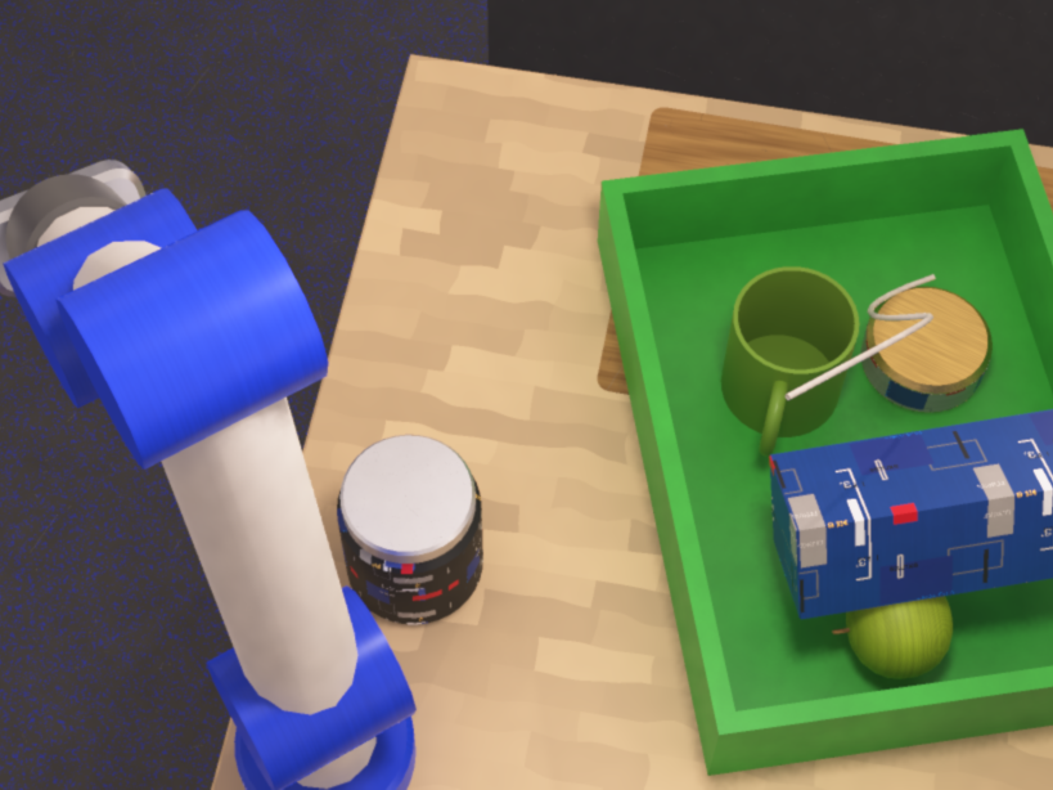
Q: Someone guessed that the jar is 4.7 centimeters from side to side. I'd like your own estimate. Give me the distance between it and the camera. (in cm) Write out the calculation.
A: True size ≈ 8.6 cm
Edge pixels: (340, 532), (481, 527)
Size in pixels = √((481 − 340)² + (532 − 527)²) = 141 px
Focal length ≈ 1920 px
Depth = focal length × true size / size in pixels = 1920 × 8.6 / 141 = 117.1 cm
